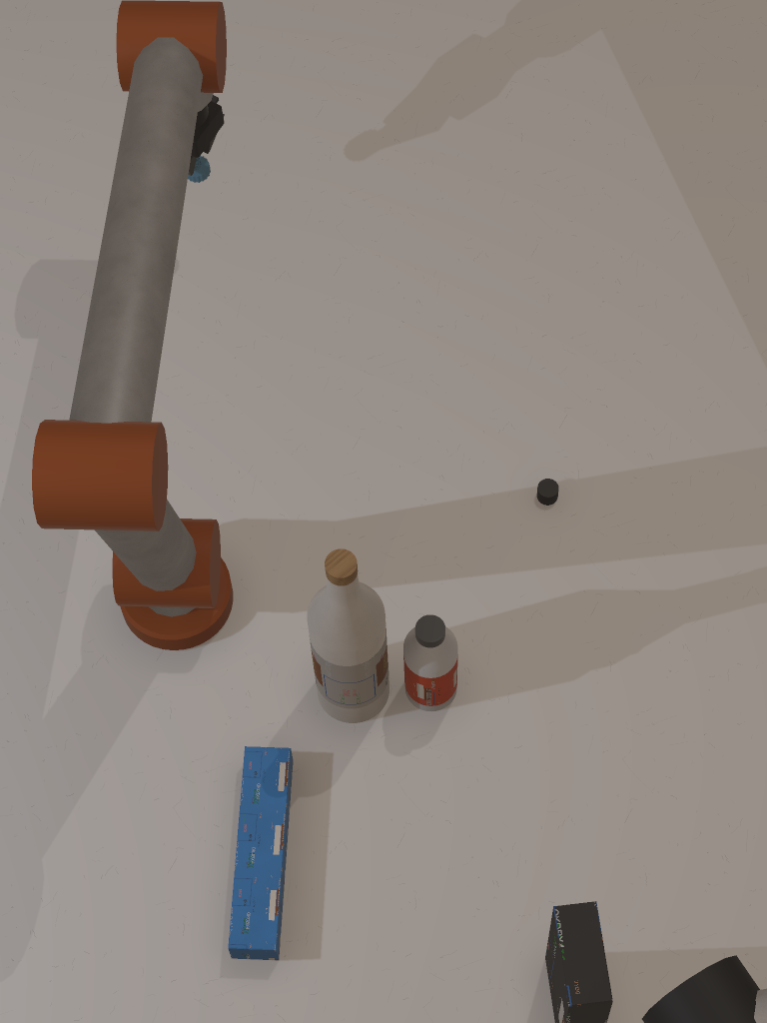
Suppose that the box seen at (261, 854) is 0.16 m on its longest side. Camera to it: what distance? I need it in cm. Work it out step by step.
Physical size ≈ 16.0 cm (given)
Edges: (253, 959), (268, 747)
Size in the image = √((268 - 253)² + (959 - 747)²) = 213 px
Focal length ≈ 2090 px
Depth = focal length × physical size / size in the image = 2090 × 16.0 / 213 = 157.0 cm
